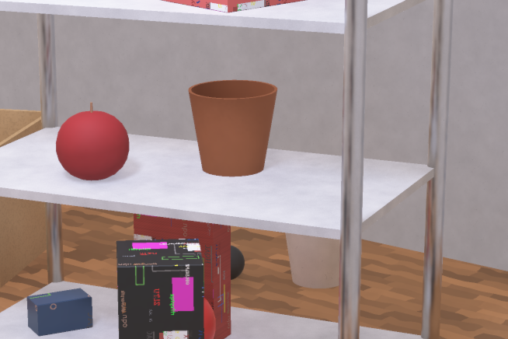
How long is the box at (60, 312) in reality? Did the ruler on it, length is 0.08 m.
0.08 m.
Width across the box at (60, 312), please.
0.05 m.
